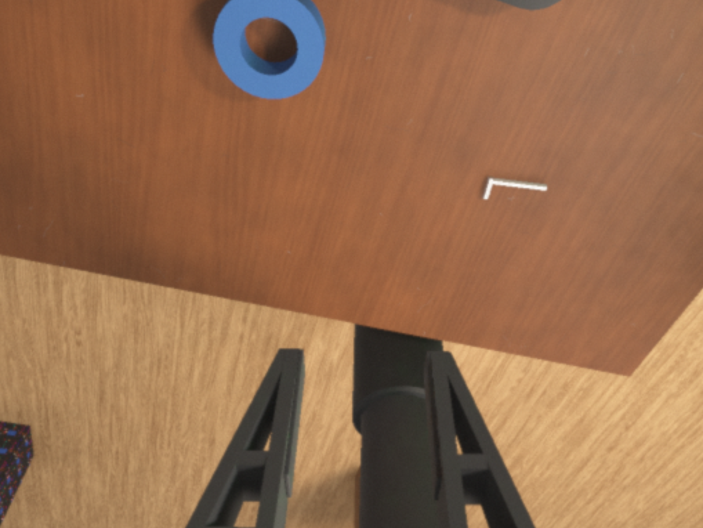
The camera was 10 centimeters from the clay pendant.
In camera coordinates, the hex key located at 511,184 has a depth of 41.2 centimeters.
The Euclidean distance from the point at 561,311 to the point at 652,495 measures 203.4 centimeters.
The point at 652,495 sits 214.4 centimeters from the camera.
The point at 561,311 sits 49 centimeters from the camera.
